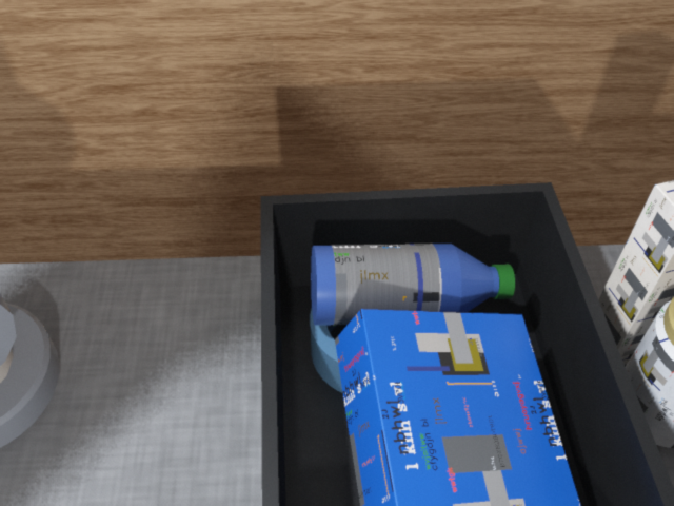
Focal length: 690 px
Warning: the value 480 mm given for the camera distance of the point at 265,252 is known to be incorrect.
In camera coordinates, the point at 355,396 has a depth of 504 mm.
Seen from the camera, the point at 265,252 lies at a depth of 563 mm.
